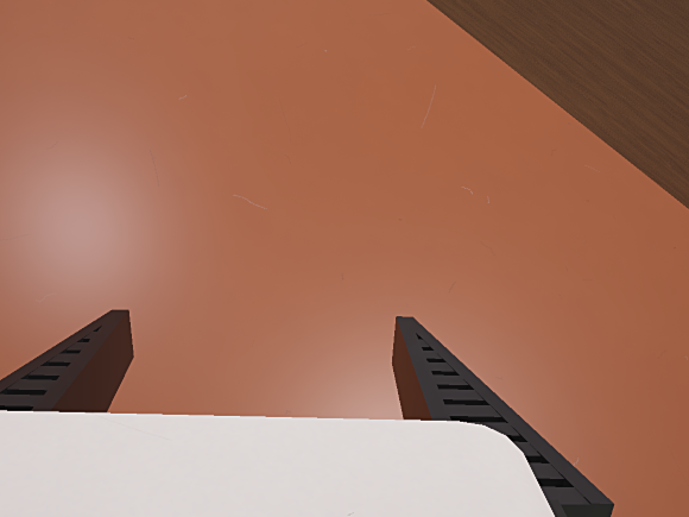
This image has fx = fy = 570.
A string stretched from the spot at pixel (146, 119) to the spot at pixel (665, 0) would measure 226 cm.
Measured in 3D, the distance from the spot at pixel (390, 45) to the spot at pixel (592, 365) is 28 cm.
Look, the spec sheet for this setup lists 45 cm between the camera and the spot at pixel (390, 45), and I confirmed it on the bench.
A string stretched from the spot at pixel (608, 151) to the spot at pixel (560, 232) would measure 10 cm.
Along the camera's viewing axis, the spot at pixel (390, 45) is 45 cm out.
